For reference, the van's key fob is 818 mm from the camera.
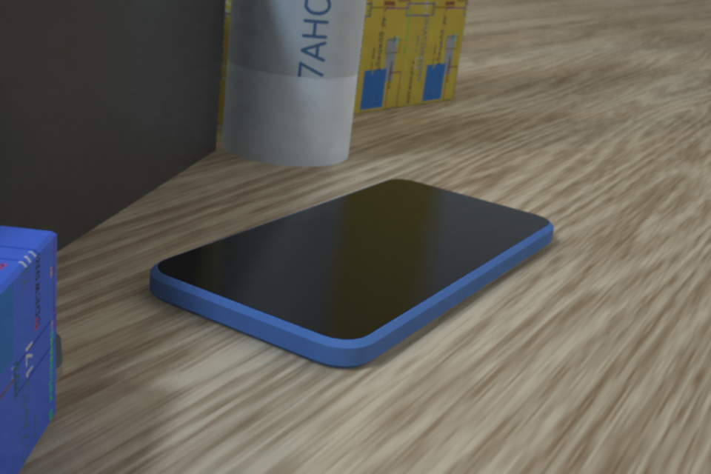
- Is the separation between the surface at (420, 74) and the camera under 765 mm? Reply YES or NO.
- YES
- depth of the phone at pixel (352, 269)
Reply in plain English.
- Estimated at 280 mm.
